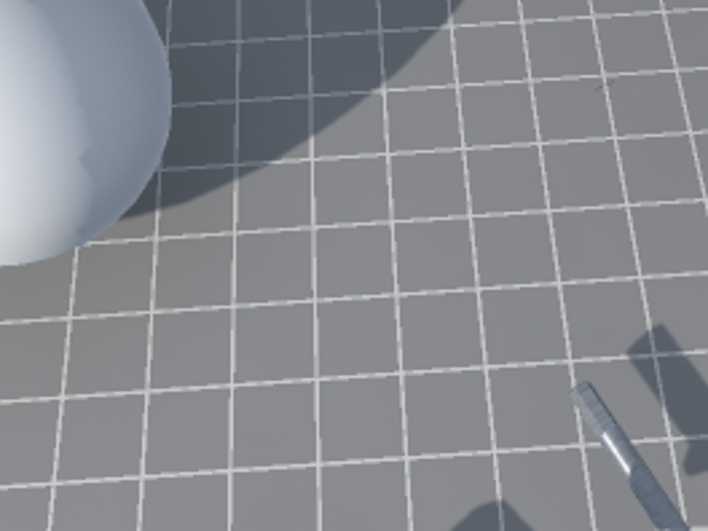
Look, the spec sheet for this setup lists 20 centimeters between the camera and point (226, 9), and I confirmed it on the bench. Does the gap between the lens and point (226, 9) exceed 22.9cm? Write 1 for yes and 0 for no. 0
